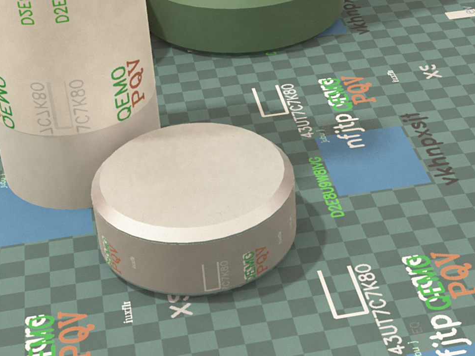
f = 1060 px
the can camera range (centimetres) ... 41.9
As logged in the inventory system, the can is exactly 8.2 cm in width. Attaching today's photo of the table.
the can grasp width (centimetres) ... 8.2
